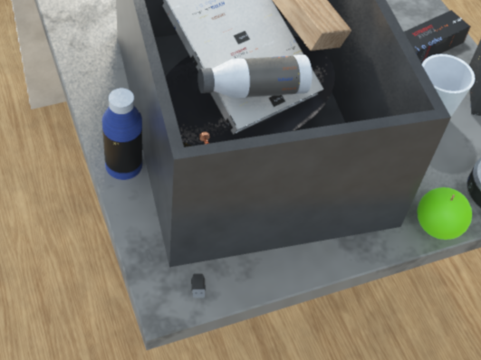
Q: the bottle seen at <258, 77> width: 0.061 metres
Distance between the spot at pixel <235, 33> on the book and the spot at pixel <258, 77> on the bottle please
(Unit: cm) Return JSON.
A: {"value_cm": 12.4}
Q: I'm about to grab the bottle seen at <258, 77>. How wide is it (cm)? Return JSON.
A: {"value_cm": 6.1}
